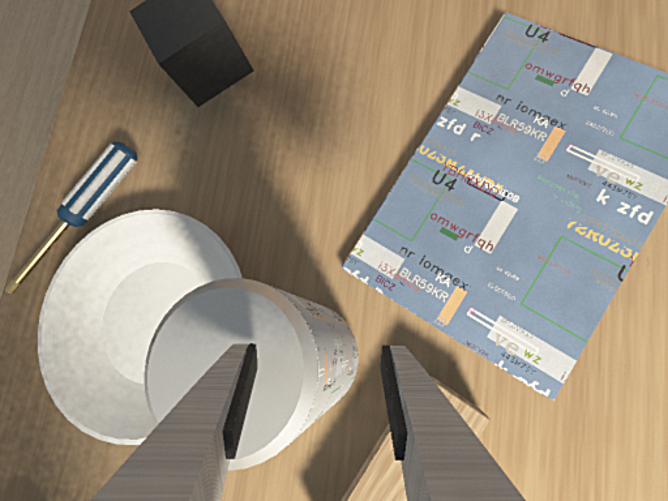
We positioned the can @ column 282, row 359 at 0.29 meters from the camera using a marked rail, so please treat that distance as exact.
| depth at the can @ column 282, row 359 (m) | 0.29 |
